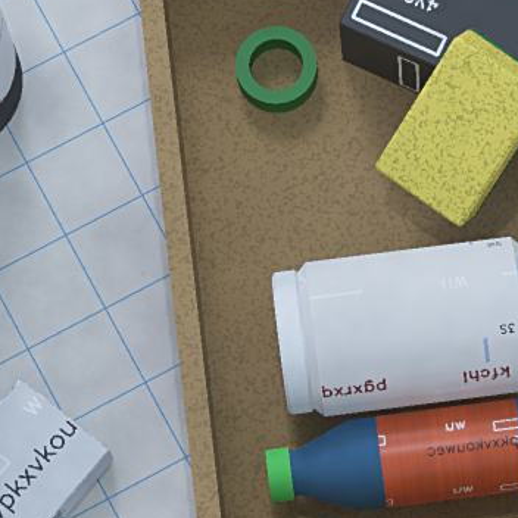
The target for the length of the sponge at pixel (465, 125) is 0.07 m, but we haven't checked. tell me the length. Roughly 0.1 m
